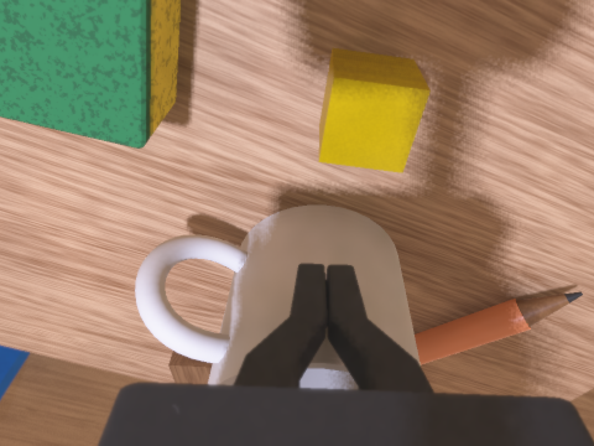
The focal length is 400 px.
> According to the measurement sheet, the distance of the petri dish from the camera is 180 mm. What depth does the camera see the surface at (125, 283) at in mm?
215 mm
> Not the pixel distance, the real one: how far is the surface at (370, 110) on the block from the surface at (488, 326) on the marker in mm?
140 mm
